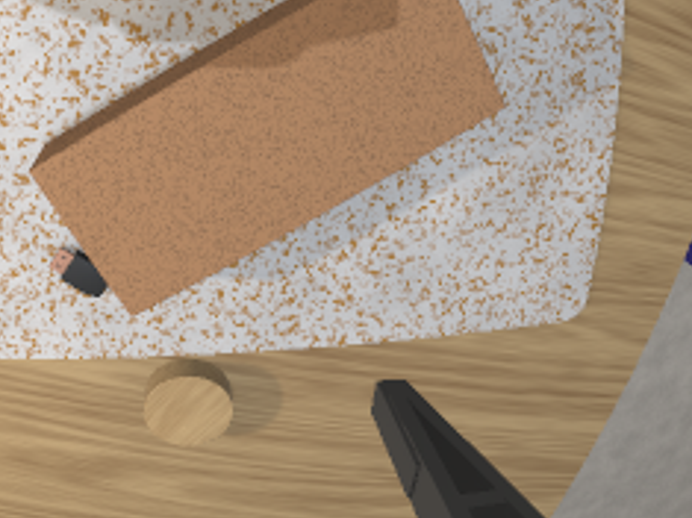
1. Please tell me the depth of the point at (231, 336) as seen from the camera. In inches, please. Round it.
Measured from the camera, the point at (231, 336) is 17 inches away.
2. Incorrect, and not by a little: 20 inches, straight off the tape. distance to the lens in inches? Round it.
Seen from the camera, the point at (231, 336) lies at a depth of 20 inches.
